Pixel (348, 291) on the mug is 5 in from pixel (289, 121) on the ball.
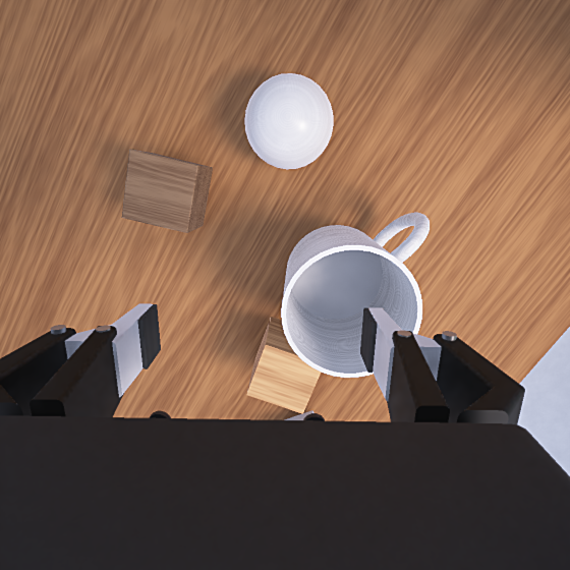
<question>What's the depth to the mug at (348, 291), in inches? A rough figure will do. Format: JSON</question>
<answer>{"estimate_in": 11}</answer>
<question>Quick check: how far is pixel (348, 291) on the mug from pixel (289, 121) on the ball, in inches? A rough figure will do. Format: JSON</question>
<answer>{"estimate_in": 5}</answer>
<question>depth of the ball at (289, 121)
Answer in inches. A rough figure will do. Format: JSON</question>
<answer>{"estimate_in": 8}</answer>
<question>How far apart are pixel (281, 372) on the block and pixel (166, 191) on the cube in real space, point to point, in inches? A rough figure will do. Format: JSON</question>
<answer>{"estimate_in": 5}</answer>
